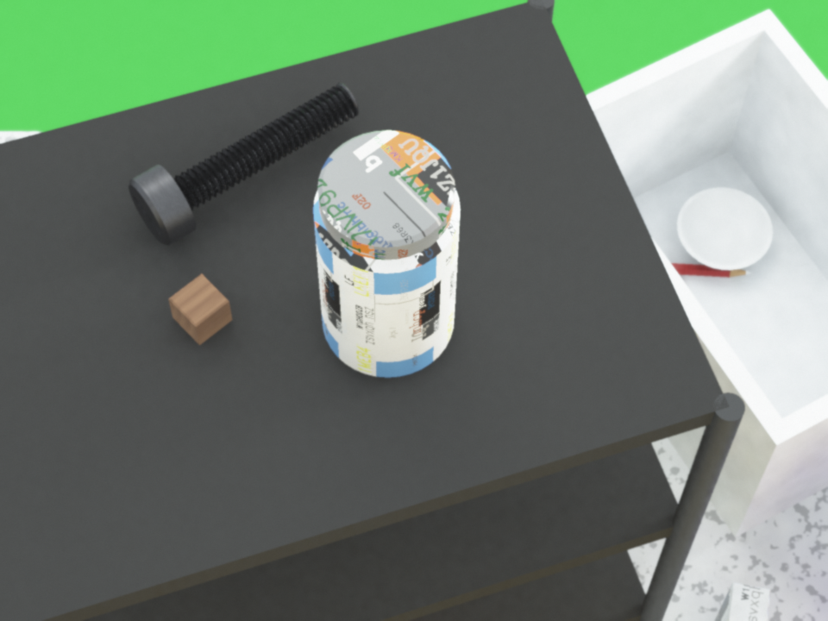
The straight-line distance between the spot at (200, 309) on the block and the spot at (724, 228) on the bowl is 688 millimetres.
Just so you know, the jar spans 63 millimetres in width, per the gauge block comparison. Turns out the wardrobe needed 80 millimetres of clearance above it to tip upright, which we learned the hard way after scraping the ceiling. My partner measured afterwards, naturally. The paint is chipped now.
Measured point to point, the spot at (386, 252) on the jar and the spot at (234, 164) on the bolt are 167 millimetres apart.
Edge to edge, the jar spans 63 millimetres.
